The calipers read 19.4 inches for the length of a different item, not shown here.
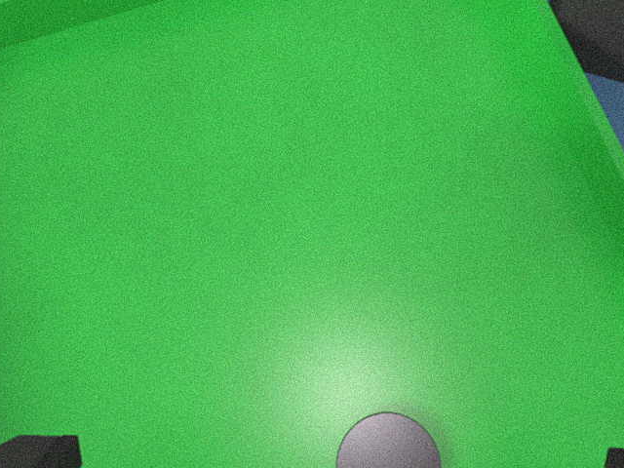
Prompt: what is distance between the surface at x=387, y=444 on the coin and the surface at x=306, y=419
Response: 0.7 inches

